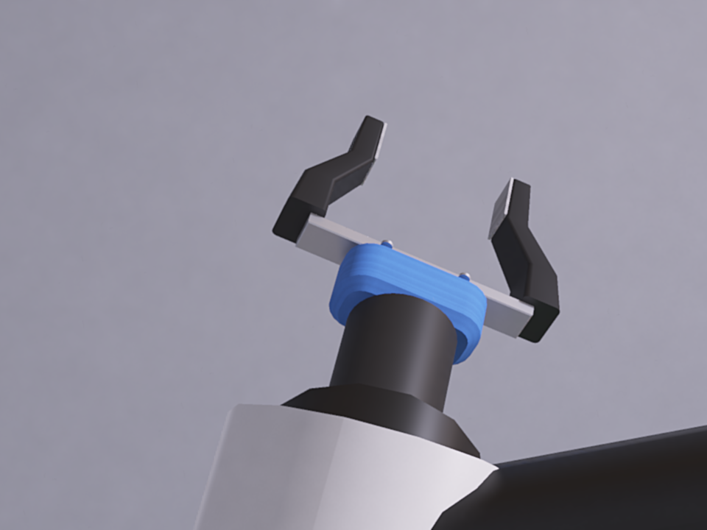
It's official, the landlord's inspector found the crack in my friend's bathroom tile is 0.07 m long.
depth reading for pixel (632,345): 1.91 m.
